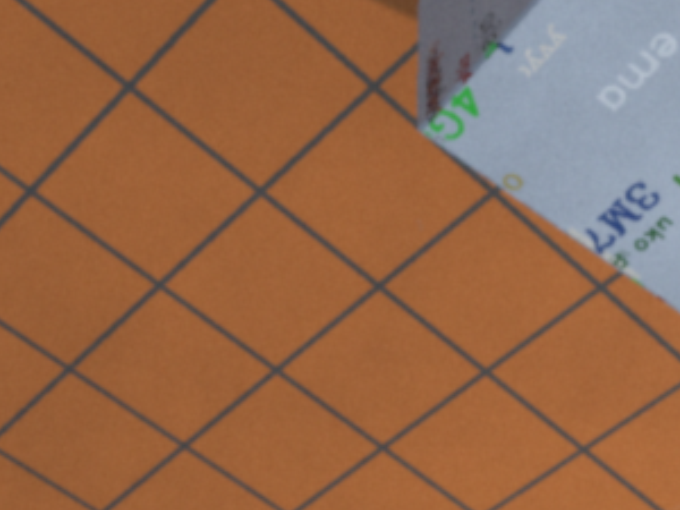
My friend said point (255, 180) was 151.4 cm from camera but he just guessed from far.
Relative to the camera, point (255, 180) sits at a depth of 31 cm.
